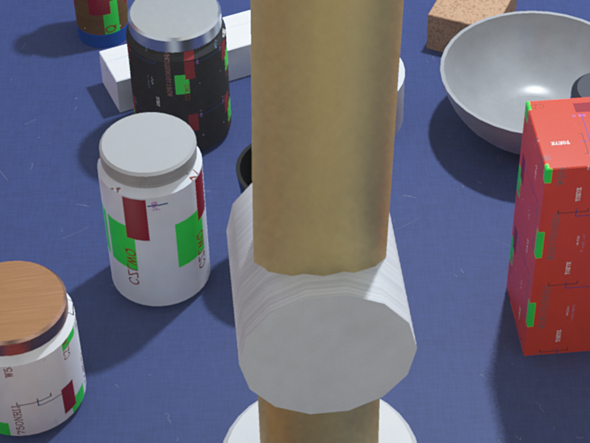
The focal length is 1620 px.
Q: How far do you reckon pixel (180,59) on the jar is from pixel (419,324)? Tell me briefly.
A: I'd say 28.5 cm.
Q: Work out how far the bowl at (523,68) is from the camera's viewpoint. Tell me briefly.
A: It's 141.6 cm away.
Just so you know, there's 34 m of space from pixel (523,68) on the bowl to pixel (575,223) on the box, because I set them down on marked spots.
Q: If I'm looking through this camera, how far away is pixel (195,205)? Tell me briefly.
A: 118.5 cm.
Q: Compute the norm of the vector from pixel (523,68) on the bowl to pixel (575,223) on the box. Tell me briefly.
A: About 33.9 cm, going by the photo. Is 34 m a typo?
